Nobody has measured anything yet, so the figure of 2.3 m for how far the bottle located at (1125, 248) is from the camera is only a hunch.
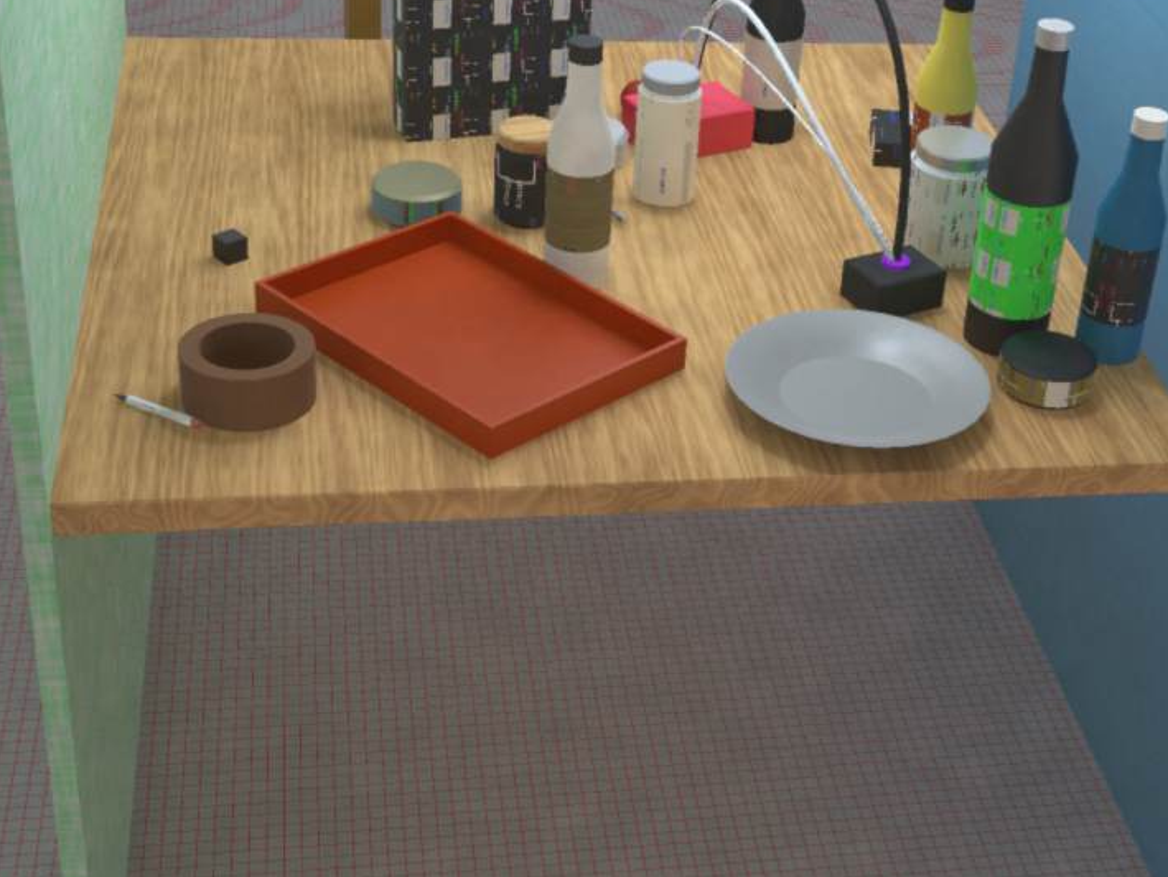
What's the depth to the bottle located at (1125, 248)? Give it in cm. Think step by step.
True size ≈ 23.6 cm
Edge pixels: (1102, 364), (1153, 110)
Size in the image = sqrt((1153 - 1102)^2 + (364 - 110)^2) = 259 px
Focal length ≈ 2100 px
Depth = focal length * true size / size in the image = 2100 * 23.6 / 259 = 191.4 cm
